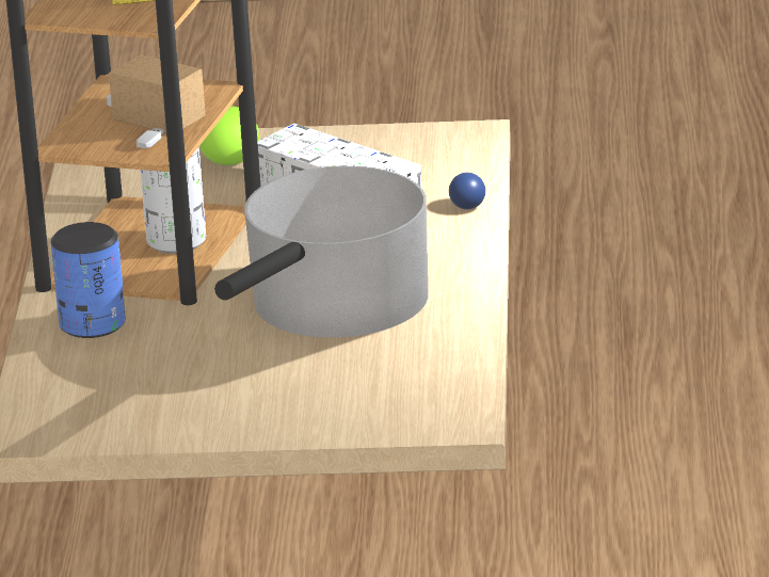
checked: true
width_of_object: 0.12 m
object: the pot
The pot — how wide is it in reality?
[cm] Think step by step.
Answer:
True span = 12.0 cm (your figure)
Answer: 12.0 cm
